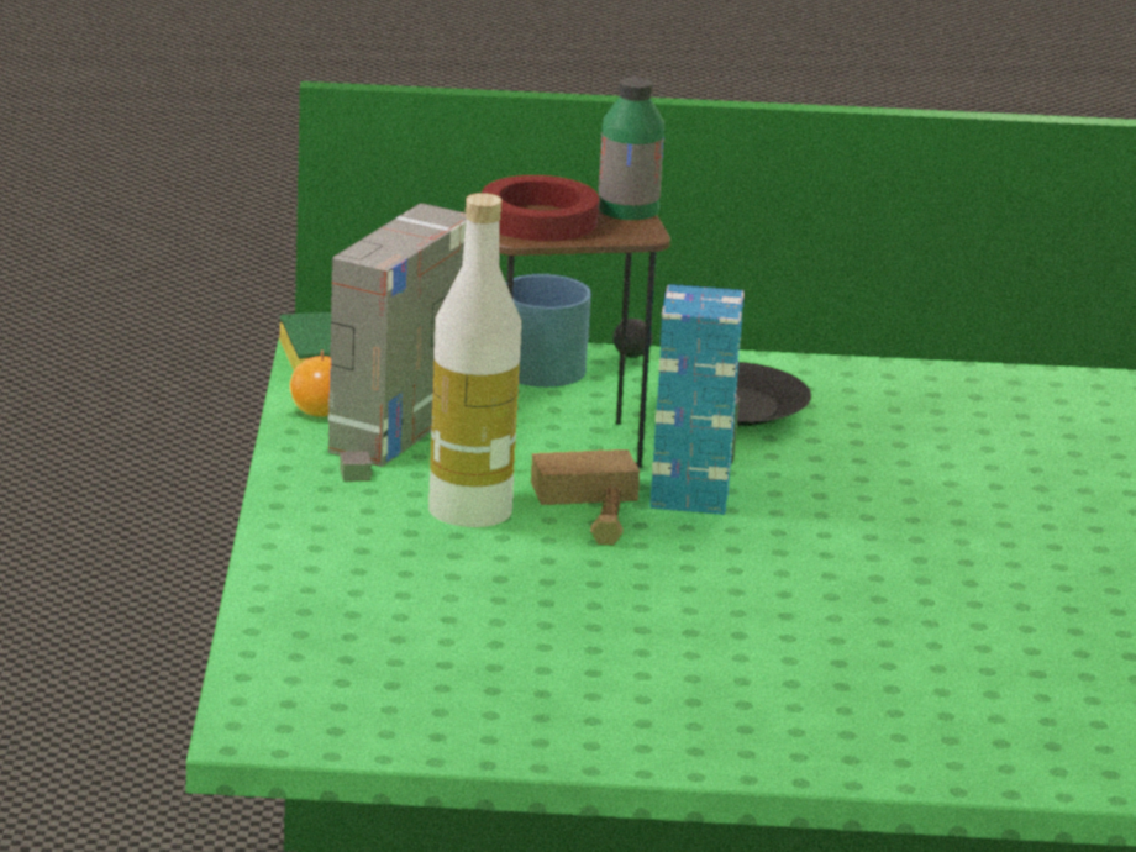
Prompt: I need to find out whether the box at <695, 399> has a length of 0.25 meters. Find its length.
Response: Around 0.21 meters

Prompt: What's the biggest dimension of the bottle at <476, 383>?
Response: Around 0.31 meters

